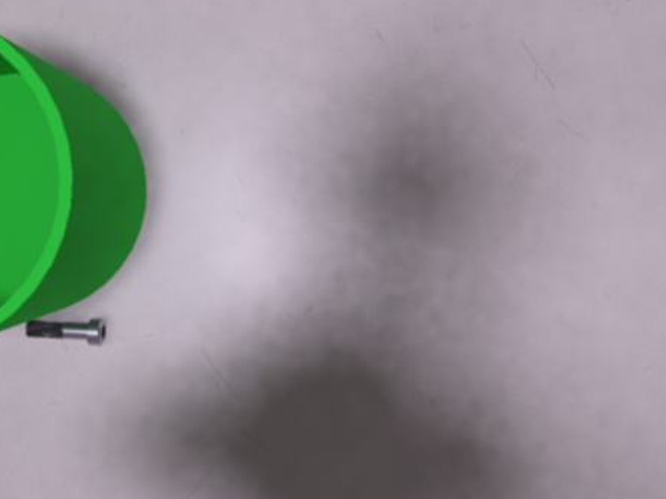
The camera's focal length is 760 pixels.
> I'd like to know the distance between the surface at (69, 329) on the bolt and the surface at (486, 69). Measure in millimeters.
164
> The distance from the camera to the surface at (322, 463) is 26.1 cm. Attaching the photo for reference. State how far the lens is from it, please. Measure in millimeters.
261
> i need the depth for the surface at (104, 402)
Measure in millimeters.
259
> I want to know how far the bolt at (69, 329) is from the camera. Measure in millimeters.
250
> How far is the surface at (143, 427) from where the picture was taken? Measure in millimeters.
259
